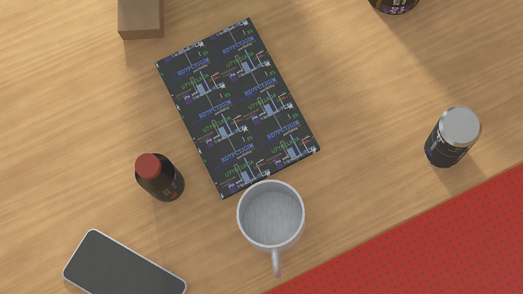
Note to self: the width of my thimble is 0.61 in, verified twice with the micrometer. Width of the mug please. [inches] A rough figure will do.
About 3 in.
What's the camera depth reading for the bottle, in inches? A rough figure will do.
About 36 in.
